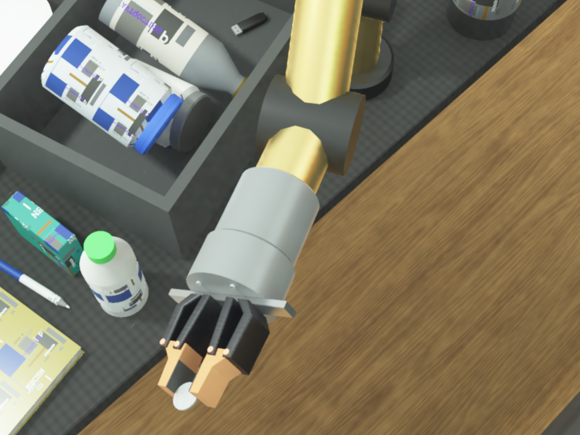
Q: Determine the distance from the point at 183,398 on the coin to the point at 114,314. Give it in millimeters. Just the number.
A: 338
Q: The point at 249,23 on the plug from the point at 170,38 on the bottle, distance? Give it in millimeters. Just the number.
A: 163
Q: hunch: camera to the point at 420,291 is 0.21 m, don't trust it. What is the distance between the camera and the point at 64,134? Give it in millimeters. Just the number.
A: 1042
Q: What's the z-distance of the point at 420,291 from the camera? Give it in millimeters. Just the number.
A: 1702
